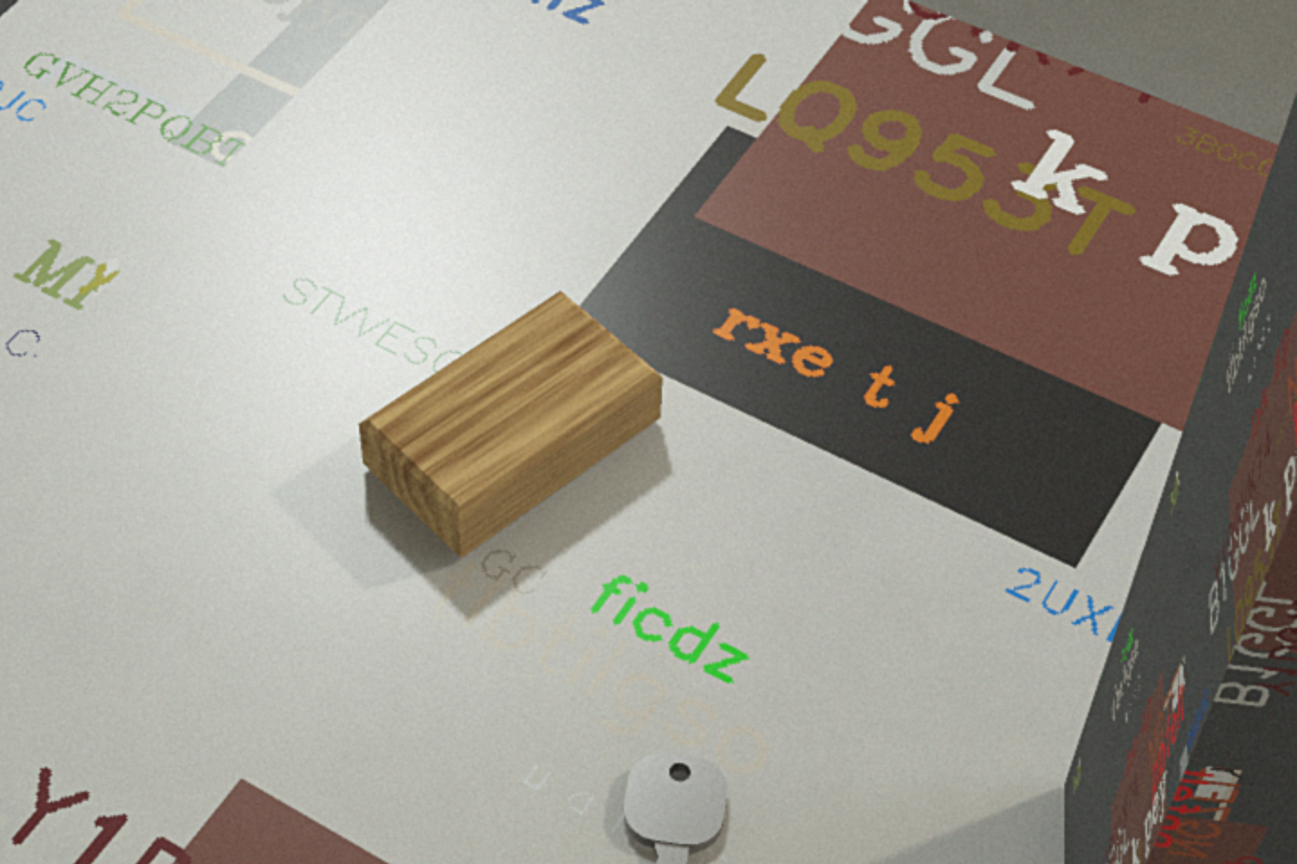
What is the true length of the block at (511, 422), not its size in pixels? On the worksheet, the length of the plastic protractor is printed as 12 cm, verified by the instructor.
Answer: Approx. 5.5 cm.
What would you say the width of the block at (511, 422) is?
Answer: Approx. 3.3 cm.
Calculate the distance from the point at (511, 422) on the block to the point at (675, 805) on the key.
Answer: Approx. 8.5 cm.
